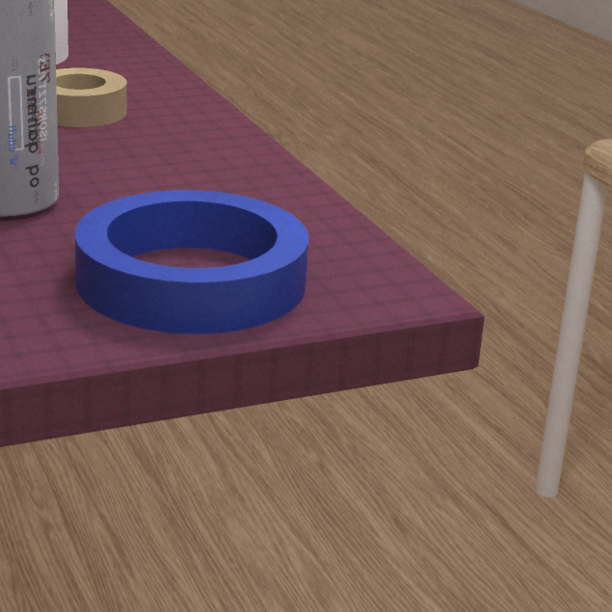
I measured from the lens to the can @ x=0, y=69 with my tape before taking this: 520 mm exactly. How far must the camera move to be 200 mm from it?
That would be 320 mm.
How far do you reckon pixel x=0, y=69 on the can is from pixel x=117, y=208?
70 mm
